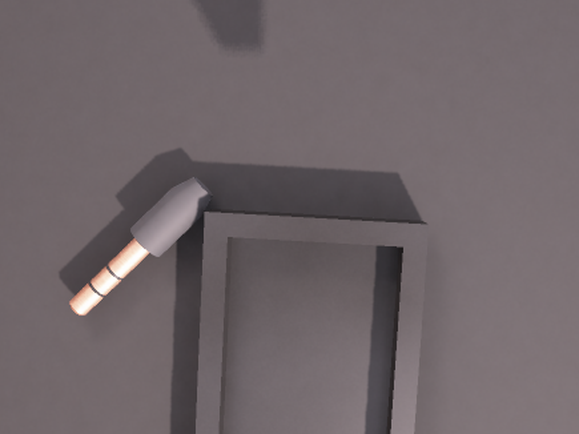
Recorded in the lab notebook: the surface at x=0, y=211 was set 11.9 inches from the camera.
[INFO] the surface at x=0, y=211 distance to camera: 11.9 inches.
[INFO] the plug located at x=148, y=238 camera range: 11.2 inches.
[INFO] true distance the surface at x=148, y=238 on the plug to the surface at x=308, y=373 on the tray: 3.3 inches.
